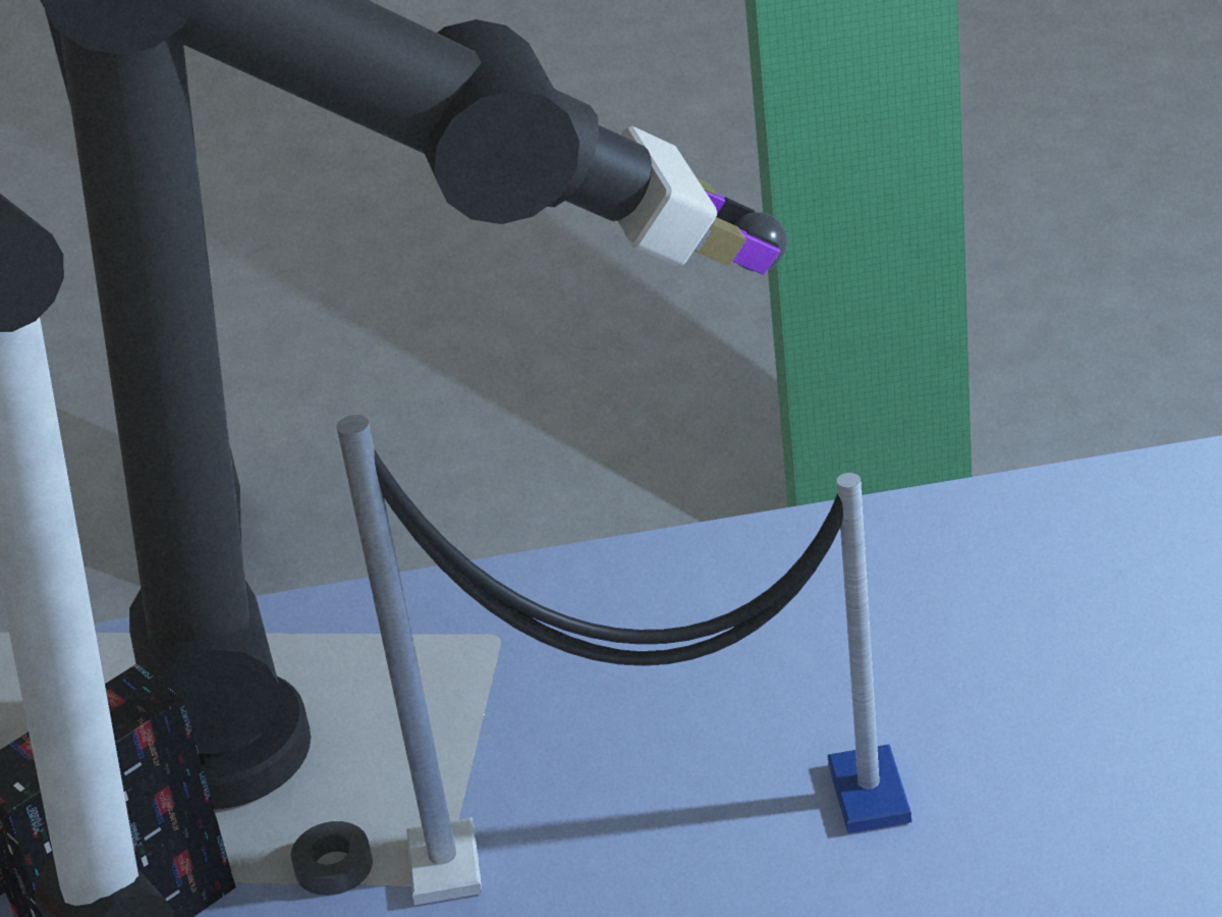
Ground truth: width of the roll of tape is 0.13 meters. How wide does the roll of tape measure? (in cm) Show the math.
Actual size = 13.0 cm, as given
There's nothing to calculate: the width is 13.0 cm.
